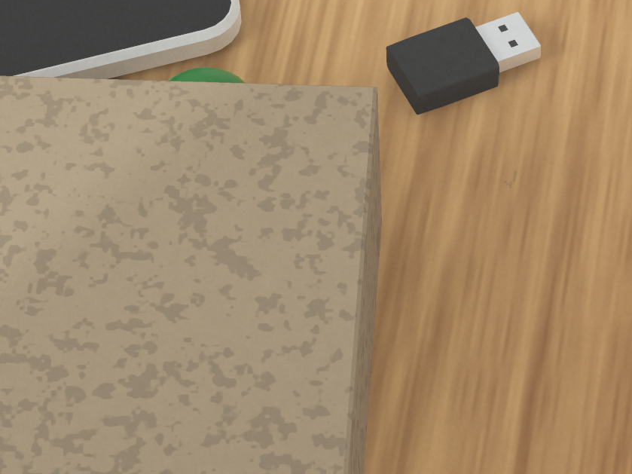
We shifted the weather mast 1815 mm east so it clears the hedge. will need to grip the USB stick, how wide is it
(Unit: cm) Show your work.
Depth ≈ 68.8 cm
Edge pixels: (452, 22), (477, 93)
Apparent span = √((477 - 452)² + (93 - 22)²) = 75 px
Focal length ≈ 2970 px
Actual span = depth × apparent span / focal length = 68.8 × 75 / 2970 = 1.7 cm
